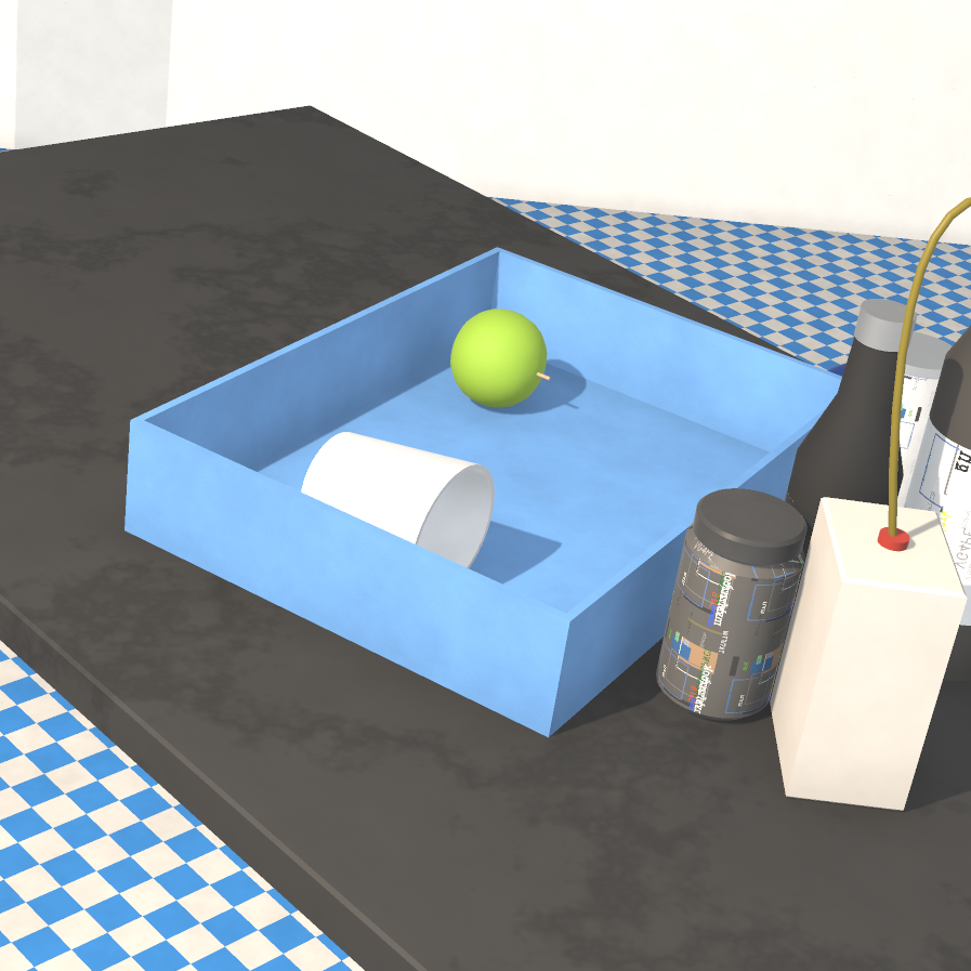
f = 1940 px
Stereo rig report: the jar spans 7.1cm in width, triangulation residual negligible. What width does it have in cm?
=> 7.1
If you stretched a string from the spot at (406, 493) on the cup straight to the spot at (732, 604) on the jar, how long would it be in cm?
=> 21.7
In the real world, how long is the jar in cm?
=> 14.2
